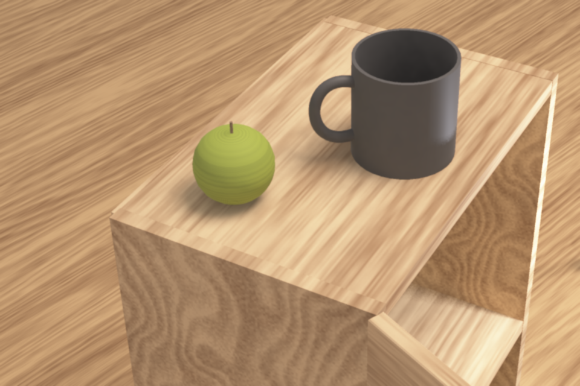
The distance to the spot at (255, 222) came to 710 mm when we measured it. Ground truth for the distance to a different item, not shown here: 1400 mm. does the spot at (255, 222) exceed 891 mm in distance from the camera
Nope.
